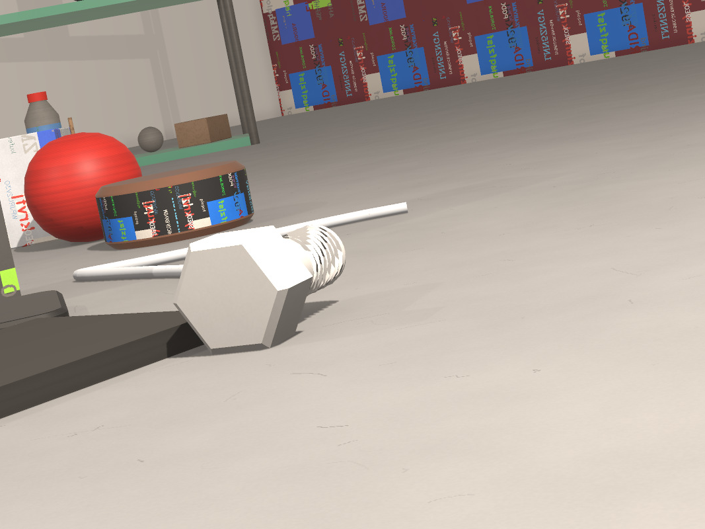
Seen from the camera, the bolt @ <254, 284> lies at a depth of 37 centimetres.
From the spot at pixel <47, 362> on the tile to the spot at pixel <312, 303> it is 10 centimetres.
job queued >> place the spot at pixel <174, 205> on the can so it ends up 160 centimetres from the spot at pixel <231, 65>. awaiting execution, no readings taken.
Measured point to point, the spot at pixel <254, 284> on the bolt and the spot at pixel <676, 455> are 17 centimetres apart.
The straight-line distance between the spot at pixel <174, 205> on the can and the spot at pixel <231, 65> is 167 centimetres.
